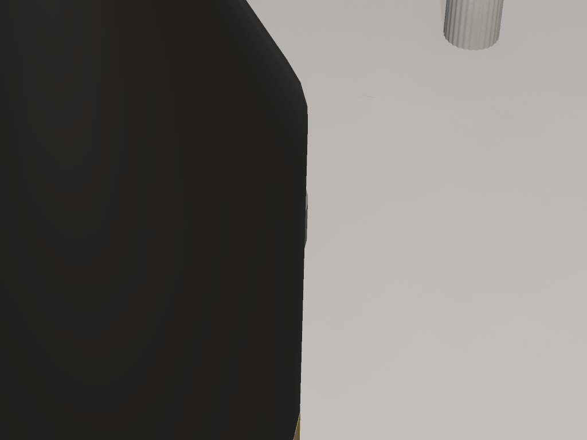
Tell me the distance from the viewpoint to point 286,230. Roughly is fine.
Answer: 0.29m
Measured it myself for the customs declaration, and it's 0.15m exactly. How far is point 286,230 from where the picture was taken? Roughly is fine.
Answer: 0.15m
